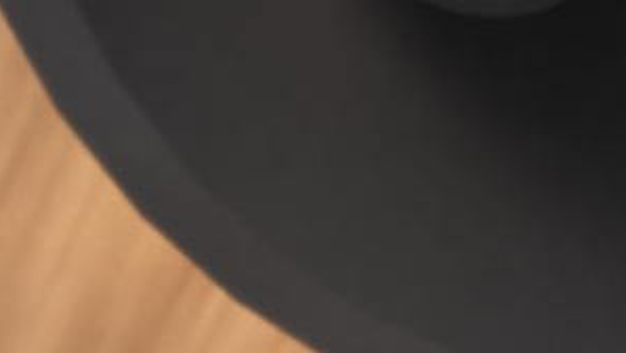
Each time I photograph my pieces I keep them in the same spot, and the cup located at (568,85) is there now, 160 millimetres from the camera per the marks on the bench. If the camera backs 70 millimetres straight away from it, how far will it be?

230 millimetres.

